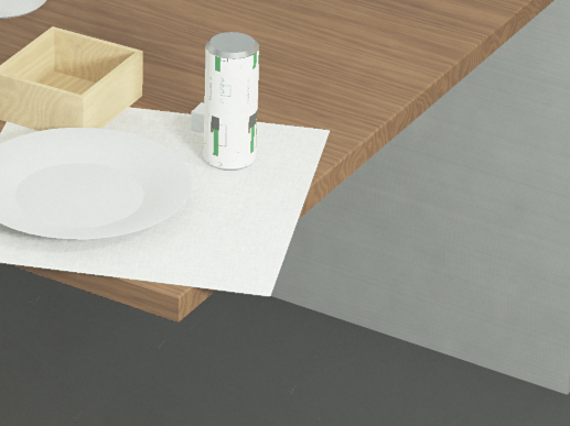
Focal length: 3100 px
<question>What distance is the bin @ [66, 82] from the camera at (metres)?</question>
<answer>3.27 m or so.</answer>
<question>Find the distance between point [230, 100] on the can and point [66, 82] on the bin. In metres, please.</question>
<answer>The distance is about 0.26 m.</answer>
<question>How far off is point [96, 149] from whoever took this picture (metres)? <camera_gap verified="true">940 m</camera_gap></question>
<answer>It looks closer to 3.13 m, so I'd double-check that 940 m.</answer>
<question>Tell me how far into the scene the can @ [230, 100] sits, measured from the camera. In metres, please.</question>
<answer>It's roughly 3.08 m from the lens.</answer>
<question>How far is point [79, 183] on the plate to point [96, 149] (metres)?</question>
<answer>Looks like 0.06 m.</answer>
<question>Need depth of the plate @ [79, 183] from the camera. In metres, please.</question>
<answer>Roughly 3.08 m.</answer>
